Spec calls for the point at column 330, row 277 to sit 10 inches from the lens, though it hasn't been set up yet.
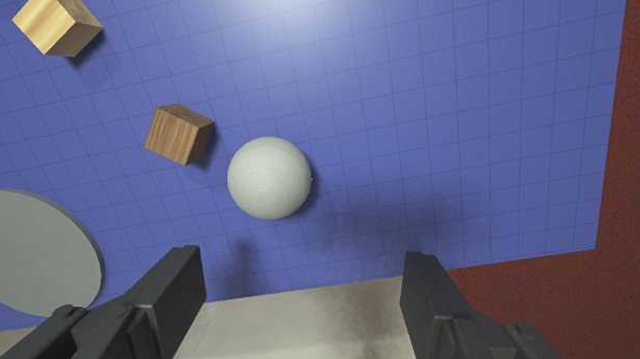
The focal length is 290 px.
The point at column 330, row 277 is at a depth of 7.3 inches.
